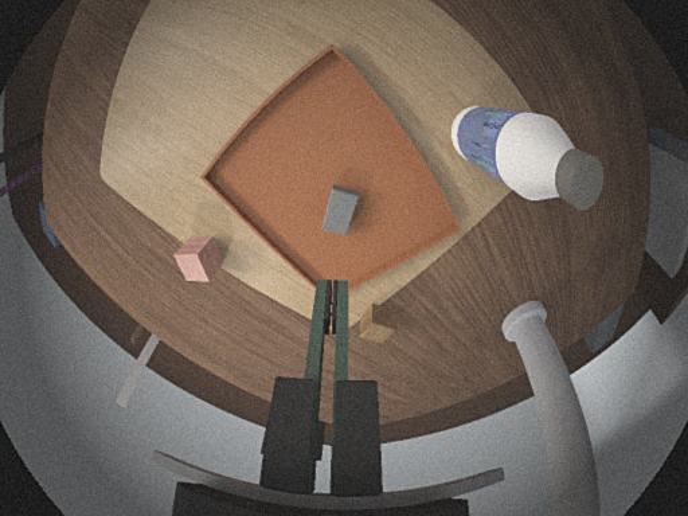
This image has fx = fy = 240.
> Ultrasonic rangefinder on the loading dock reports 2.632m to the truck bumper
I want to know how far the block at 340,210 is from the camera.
0.222m
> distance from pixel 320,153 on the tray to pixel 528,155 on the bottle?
0.172m
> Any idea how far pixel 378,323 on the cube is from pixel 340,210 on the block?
0.155m
